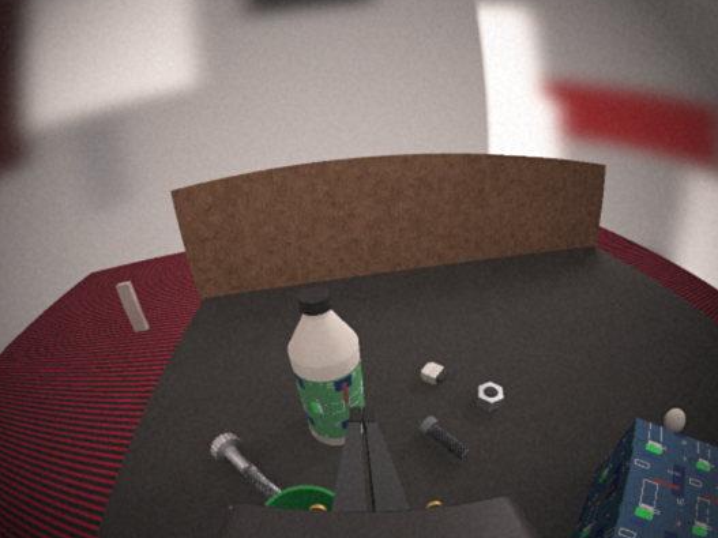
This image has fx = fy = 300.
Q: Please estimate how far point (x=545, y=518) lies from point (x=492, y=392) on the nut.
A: 182 millimetres
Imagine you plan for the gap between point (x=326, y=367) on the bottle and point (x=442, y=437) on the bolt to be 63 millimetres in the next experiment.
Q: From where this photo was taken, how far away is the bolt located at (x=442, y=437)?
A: 285 millimetres
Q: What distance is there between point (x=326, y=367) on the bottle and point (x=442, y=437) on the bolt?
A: 157 millimetres
